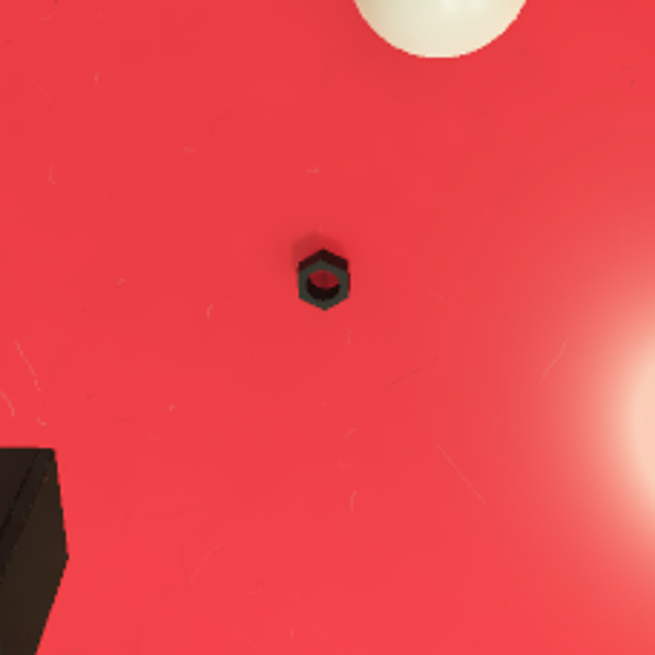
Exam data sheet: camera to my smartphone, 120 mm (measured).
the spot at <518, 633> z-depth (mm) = 376
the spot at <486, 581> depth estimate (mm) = 367
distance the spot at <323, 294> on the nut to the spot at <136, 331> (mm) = 53
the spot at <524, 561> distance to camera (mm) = 362
